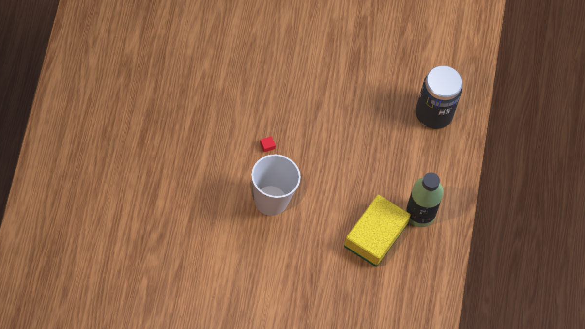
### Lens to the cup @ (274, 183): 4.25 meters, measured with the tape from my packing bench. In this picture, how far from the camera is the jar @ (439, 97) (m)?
4.25 meters.

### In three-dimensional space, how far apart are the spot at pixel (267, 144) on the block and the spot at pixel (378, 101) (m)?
0.24 meters.

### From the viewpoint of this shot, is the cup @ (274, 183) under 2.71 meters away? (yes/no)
No.

